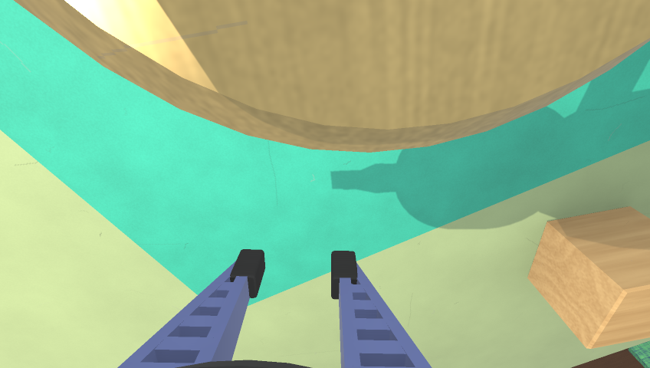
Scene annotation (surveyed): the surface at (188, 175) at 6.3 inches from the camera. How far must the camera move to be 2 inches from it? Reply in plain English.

It works out to 4.3 inches.

